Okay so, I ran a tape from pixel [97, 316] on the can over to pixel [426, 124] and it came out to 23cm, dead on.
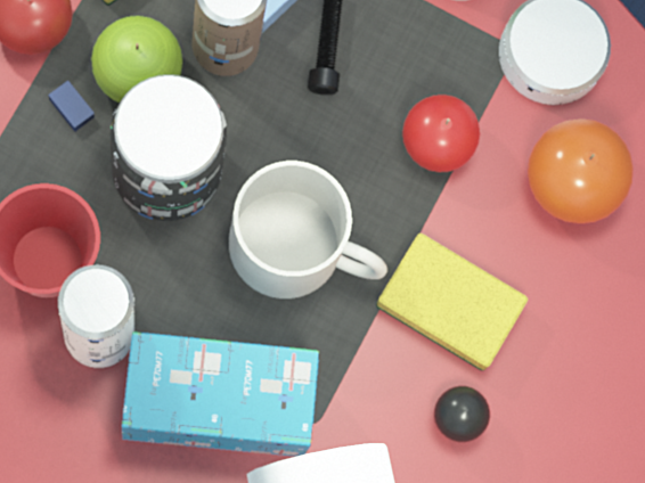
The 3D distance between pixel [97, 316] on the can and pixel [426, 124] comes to 23cm.
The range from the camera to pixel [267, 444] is 115cm.
